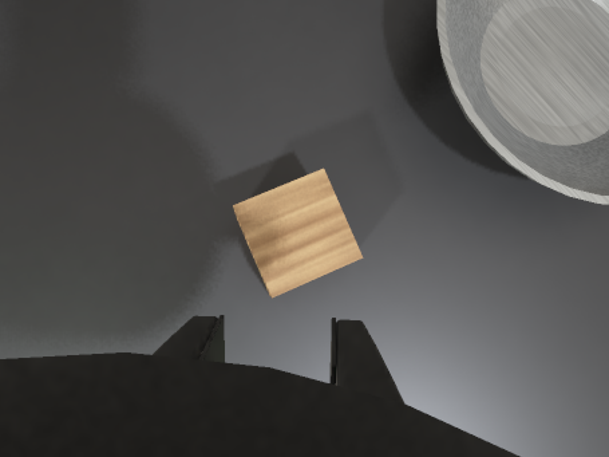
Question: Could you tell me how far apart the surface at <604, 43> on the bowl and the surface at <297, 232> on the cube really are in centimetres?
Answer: 16

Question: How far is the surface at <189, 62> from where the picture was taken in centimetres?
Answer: 22.8

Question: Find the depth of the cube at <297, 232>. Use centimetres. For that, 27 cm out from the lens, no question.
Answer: 27

